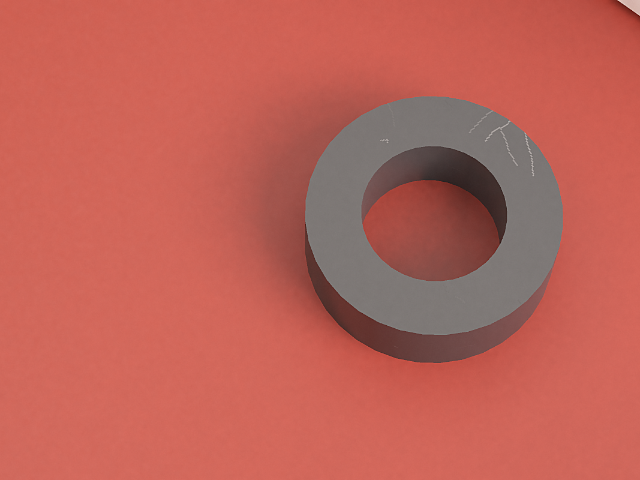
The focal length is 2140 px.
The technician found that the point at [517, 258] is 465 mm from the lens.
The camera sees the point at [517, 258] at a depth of 465 mm.
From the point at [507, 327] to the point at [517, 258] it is 16 mm.
